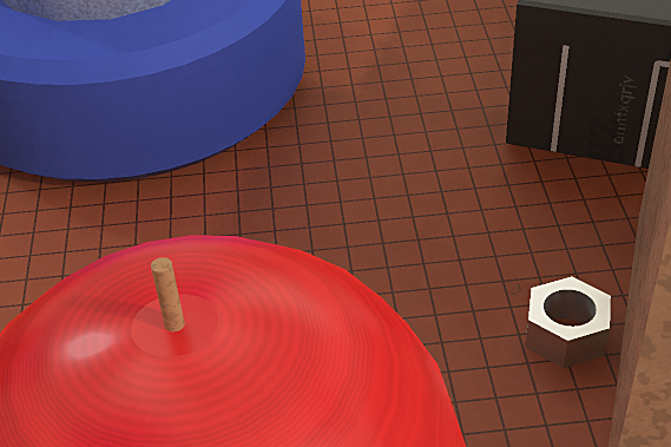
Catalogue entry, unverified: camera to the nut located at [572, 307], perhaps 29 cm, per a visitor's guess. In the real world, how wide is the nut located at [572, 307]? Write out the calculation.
Distance from the camera: about 21.6 cm
Endpoints: (529, 318), (609, 326)
Size in the image = sqrt((609 - 529)^2 + (326 - 318)^2) = 80 px
Focal length: about 1080 px
Actual size = distance from the camera * size in the image / focal length = 21.6 * 80 / 1080 = 1.6 cm
